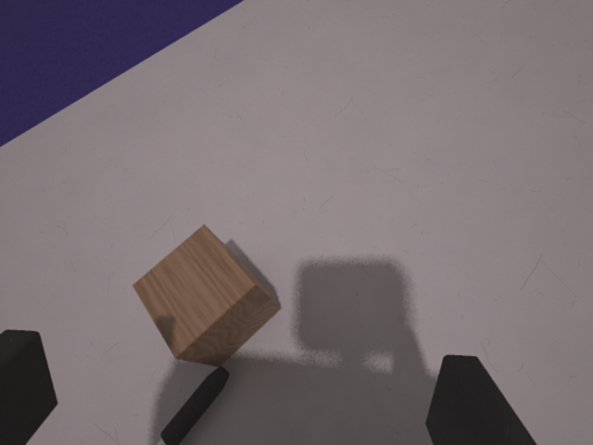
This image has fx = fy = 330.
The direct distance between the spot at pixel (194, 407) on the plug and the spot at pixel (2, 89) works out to 2433 millimetres.
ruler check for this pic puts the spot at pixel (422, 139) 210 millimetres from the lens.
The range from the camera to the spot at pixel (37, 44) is 2013 millimetres.
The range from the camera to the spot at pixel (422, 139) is 210 millimetres.
